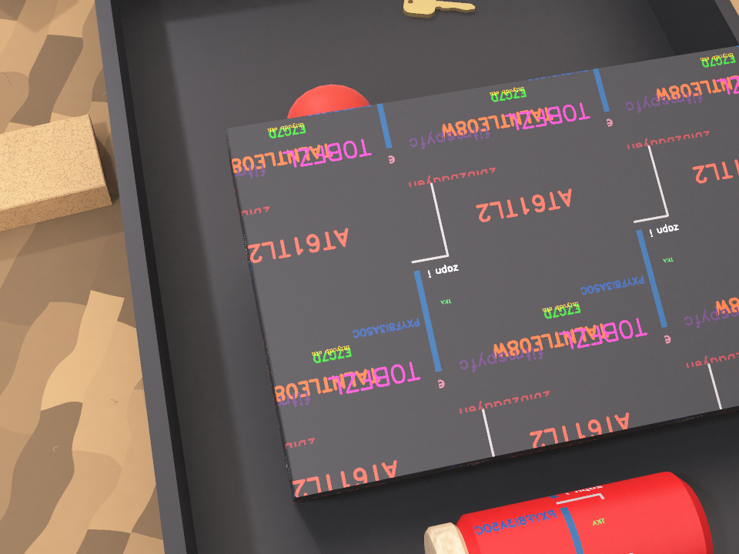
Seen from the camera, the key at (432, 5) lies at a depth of 81.4 cm.
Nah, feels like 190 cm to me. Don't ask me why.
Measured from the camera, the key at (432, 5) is 81.4 cm away.
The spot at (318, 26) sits 80.6 cm from the camera.
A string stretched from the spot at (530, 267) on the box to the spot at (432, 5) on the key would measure 30.3 cm.
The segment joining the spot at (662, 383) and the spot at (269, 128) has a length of 24.3 cm.
